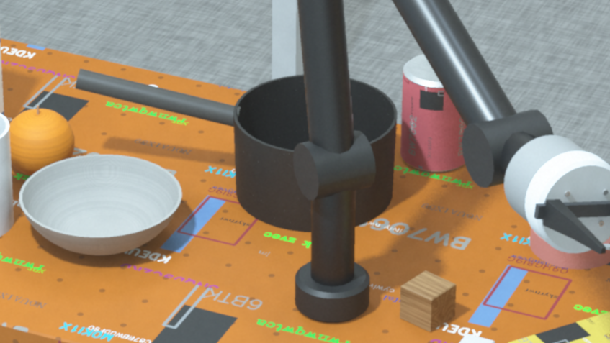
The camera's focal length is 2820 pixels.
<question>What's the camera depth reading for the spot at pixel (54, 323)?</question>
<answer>Approximately 2.75 metres</answer>
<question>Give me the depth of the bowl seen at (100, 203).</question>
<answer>Approximately 2.93 metres</answer>
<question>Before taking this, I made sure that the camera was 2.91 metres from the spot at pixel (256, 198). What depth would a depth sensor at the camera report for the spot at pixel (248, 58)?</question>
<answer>Approximately 4.83 metres</answer>
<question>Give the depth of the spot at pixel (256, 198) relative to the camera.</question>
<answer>2.91 metres</answer>
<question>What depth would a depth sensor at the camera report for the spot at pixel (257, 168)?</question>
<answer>Approximately 2.89 metres</answer>
